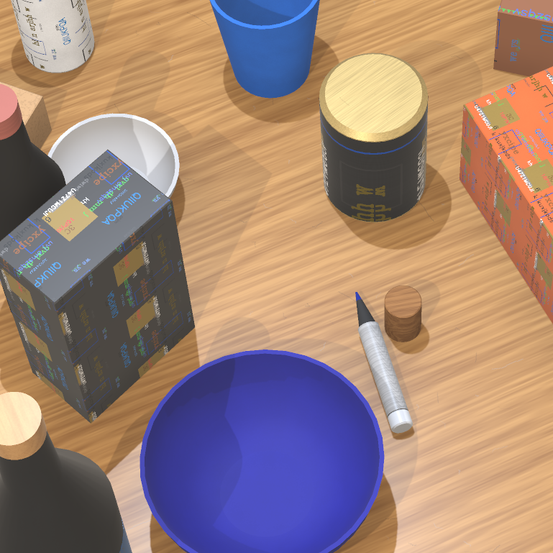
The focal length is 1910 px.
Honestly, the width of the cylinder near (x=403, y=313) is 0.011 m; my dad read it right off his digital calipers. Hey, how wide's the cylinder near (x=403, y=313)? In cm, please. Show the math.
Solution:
Real span = 1.1 cm (given)
No estimate is needed, so the answer is 1.1 cm.
